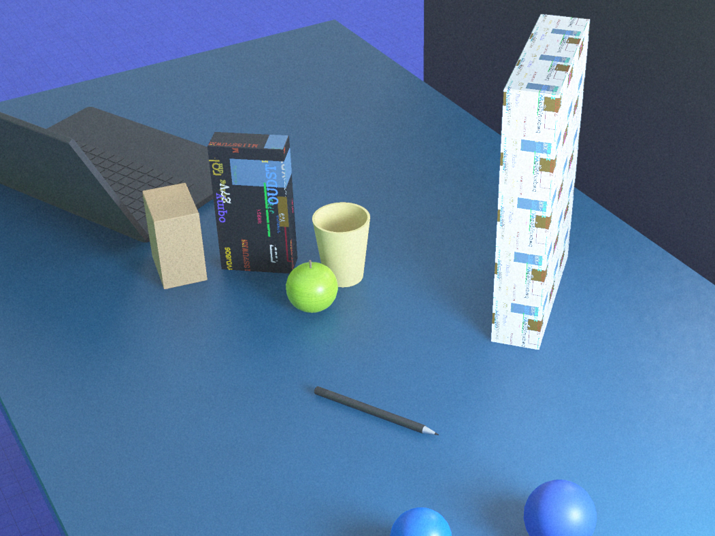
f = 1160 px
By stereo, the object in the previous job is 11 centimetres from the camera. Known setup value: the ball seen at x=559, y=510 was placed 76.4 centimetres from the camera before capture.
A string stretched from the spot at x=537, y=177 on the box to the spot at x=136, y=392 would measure 36.5 centimetres.
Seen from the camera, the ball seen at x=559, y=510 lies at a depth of 76.4 centimetres.
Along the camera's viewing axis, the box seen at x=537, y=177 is 87.8 centimetres out.
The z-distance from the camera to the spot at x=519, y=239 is 91.5 centimetres.
